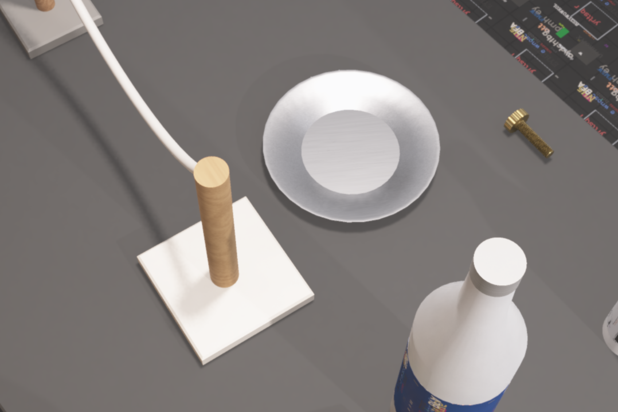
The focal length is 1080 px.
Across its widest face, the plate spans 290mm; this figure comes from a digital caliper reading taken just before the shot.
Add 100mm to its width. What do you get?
390mm

